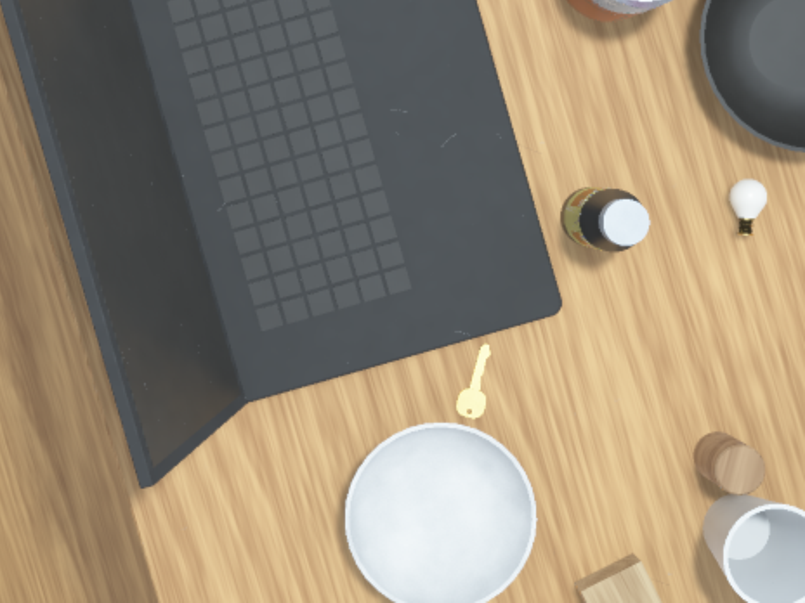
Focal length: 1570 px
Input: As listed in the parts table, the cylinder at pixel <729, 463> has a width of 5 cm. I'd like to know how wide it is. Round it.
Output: 5 cm.
